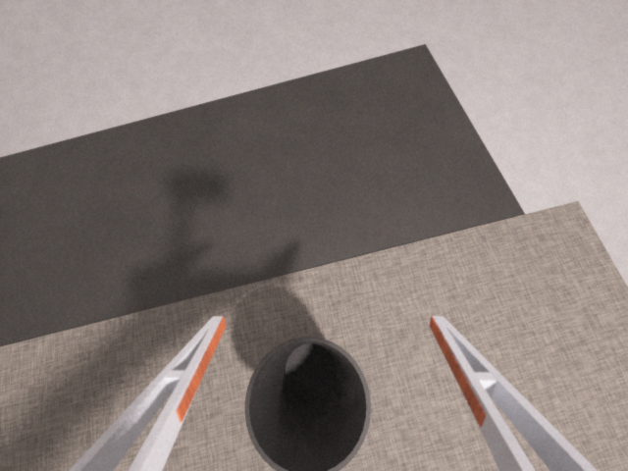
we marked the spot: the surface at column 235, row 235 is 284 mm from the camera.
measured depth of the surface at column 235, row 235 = 284 mm.
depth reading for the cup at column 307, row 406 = 222 mm.
